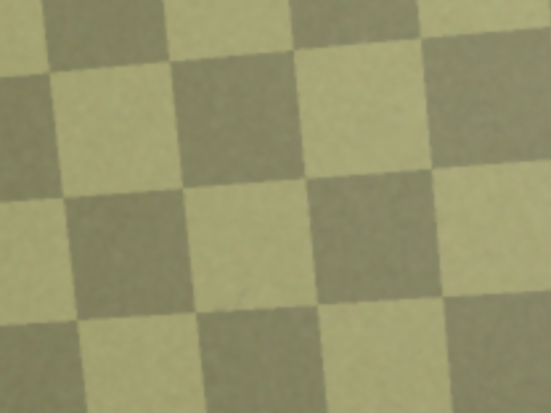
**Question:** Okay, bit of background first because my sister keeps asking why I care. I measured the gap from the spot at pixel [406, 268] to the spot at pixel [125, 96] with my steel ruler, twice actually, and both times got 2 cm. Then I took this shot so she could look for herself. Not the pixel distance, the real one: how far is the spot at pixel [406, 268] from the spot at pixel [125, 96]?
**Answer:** 2 cm

